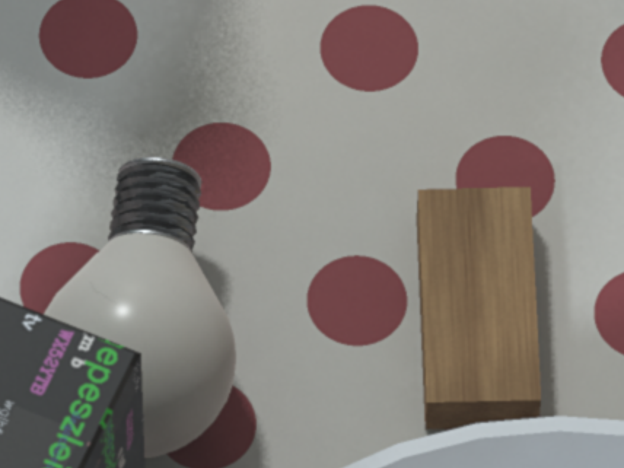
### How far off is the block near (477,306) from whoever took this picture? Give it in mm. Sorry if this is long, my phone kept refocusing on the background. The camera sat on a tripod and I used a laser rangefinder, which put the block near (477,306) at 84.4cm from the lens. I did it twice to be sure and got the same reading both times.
Using the given value, 844 millimetres.

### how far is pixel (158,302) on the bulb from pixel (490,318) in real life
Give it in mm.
I get 51 millimetres.

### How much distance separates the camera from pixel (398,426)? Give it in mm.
The depth is 846 millimetres.

